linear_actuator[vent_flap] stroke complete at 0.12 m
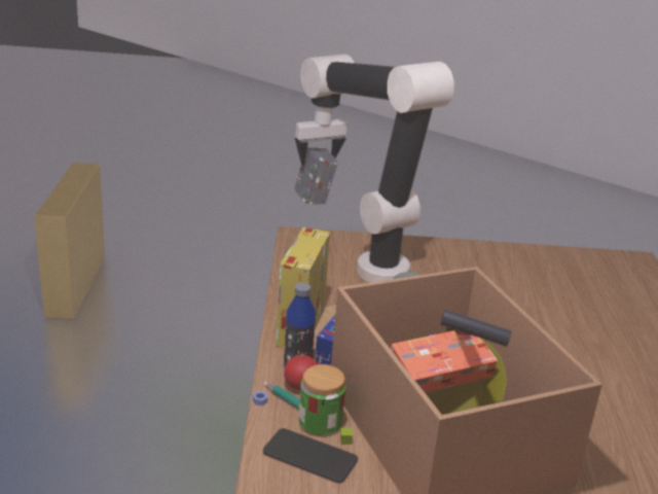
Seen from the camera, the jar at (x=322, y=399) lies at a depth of 1.58 m.
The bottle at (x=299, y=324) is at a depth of 1.73 m.
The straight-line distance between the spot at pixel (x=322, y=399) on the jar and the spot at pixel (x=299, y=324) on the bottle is 0.2 m.
